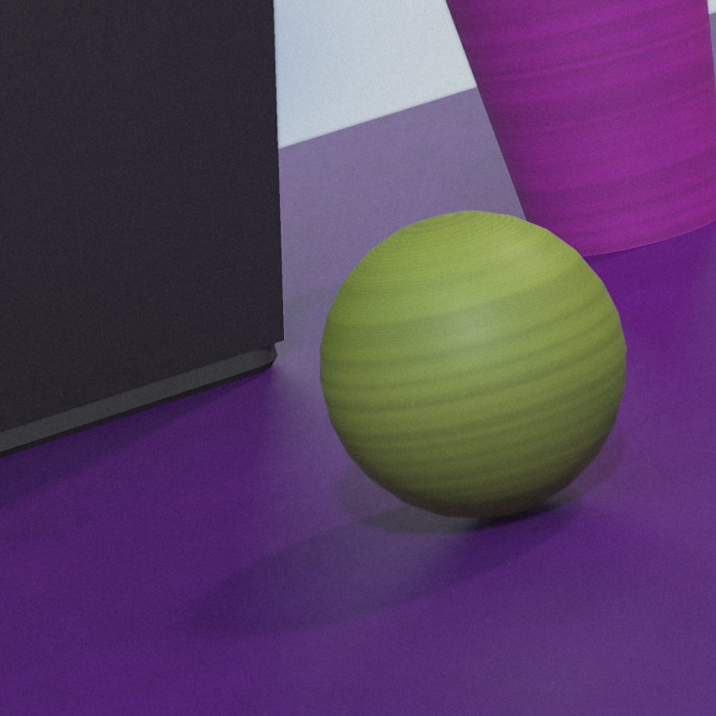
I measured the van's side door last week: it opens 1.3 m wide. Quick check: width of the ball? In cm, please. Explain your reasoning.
Distance ≈ 46.3 cm
Endpoints: (320, 364), (625, 364)
Span in the image = 625 − 320 = 305 px
Focal length ≈ 2550 px
Real span = distance × span in the image / focal length = 46.3 × 305 / 2550 = 5.5 cm
